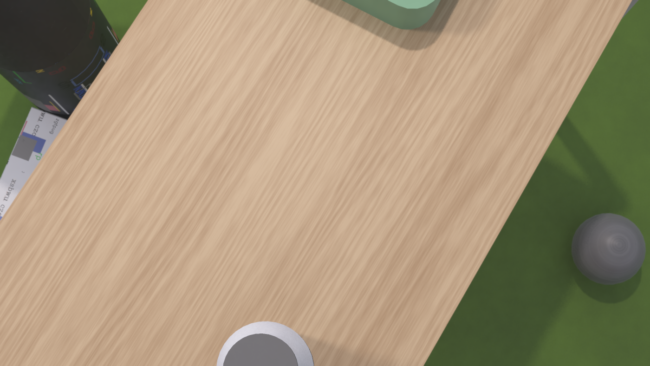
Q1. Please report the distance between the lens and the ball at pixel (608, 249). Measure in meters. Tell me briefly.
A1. Looks like 0.734 metres.

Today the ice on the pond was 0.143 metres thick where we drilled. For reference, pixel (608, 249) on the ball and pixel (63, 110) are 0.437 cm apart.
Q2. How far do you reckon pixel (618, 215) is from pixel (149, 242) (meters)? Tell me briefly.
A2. 0.407 metres

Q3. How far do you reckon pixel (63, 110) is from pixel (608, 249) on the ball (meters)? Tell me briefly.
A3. That 0.437 cm doesn't fit this picture. I'd estimate 0.437 metres.

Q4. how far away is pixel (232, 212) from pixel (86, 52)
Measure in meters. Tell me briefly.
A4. It comes to 0.23 metres.

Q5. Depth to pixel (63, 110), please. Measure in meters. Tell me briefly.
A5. It's roughly 0.754 metres from the lens.

